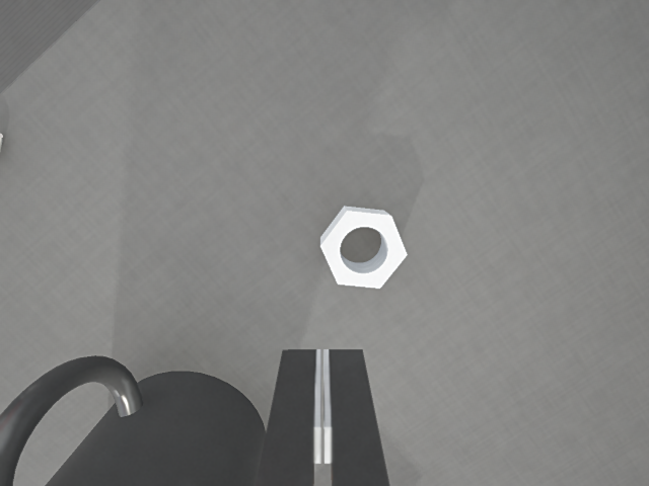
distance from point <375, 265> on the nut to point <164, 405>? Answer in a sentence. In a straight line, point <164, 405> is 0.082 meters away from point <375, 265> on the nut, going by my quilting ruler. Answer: Point <375, 265> on the nut and point <164, 405> are 0.082 meters apart.
